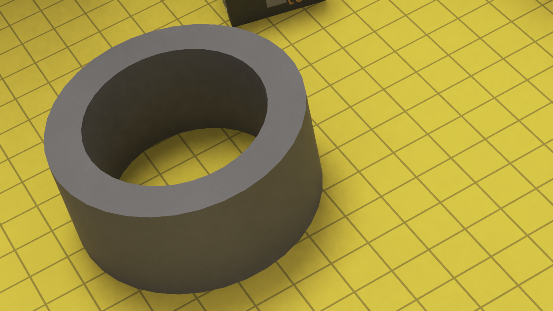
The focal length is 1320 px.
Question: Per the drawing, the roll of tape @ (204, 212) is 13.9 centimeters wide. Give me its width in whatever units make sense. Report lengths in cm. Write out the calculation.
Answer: Actual size ≈ 13.9 cm, as given
Answer: 13.9 cm
